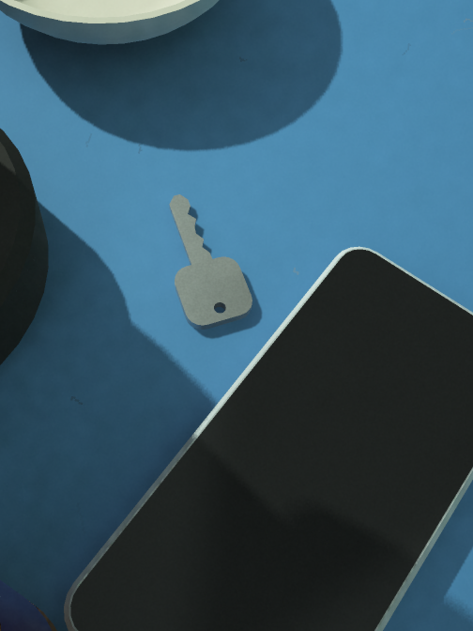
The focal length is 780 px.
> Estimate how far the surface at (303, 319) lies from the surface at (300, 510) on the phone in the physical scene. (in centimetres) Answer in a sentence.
The 3D distance between the surface at (300, 510) on the phone and the surface at (303, 319) comes to 6 cm.
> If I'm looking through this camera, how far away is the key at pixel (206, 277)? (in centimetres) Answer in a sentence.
In camera coordinates, the key at pixel (206, 277) has a depth of 26.2 cm.
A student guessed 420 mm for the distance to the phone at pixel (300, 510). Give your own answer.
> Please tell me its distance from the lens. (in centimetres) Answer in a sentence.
The z-distance from the camera to the phone at pixel (300, 510) is 22.5 cm.
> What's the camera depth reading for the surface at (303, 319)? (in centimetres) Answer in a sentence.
The distance from the camera to the surface at (303, 319) is 25.2 cm.
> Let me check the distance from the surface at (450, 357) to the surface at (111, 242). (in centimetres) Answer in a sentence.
The segment joining the surface at (450, 357) and the surface at (111, 242) has a length of 11.9 cm.
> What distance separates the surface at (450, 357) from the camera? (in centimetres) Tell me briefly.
The depth of the surface at (450, 357) is 24.9 cm.
